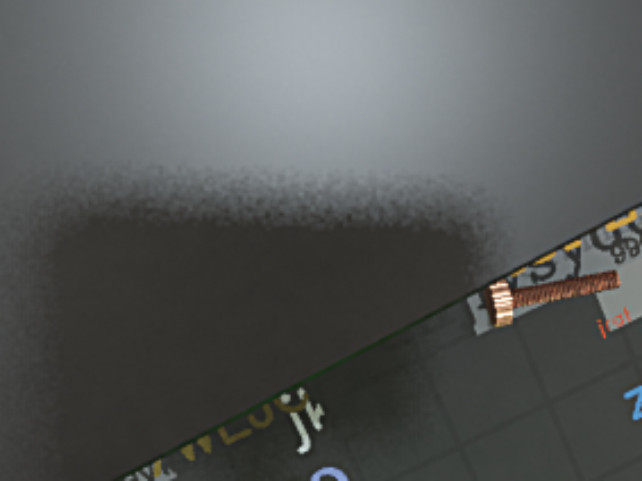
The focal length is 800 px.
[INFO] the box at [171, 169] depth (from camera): 11.2 cm
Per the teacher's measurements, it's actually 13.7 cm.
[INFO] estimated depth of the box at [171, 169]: 13.7 cm
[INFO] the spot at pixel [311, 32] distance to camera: 13.6 cm
